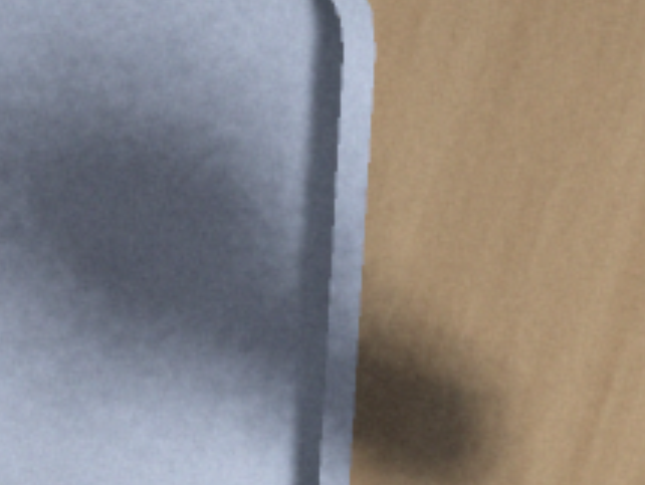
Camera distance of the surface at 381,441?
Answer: 214 millimetres
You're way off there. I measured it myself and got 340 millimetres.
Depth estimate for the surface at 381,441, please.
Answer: 340 millimetres
